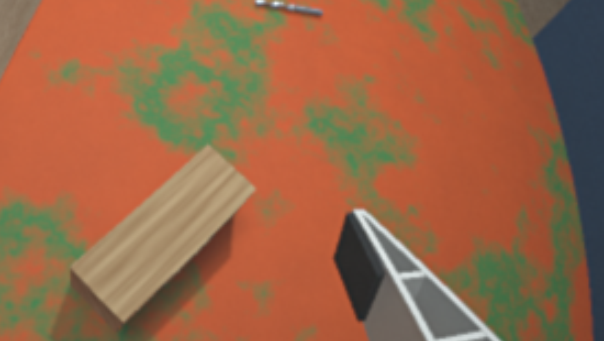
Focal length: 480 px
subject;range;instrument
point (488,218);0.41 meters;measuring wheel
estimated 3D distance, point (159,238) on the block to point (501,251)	0.302 meters
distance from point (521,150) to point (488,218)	0.112 meters
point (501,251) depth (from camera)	0.401 meters
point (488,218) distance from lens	0.41 meters
